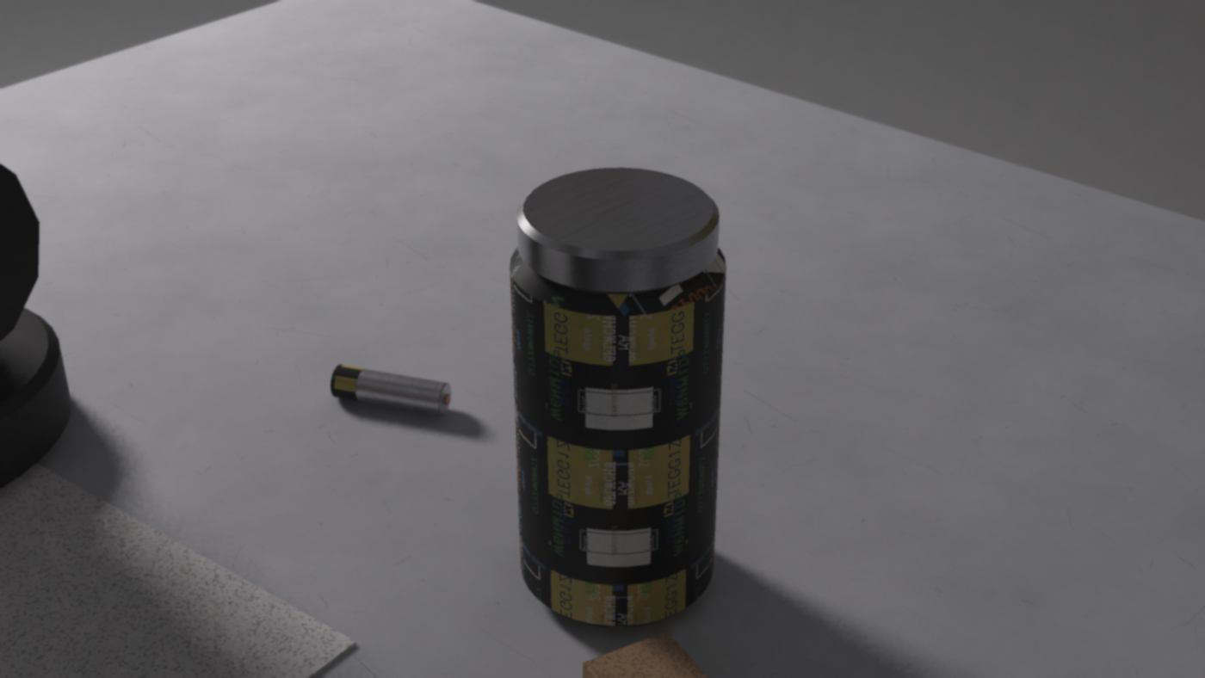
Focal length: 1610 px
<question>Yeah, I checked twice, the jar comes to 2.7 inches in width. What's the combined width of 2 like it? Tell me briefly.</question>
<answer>It works out to 5.4 inches.</answer>
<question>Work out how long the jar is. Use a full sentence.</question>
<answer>The span of the jar along its longest direction is 6.3 inches.</answer>
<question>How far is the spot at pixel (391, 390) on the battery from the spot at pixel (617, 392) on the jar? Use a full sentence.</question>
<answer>From the spot at pixel (391, 390) on the battery to the spot at pixel (617, 392) on the jar it is 7.7 inches.</answer>
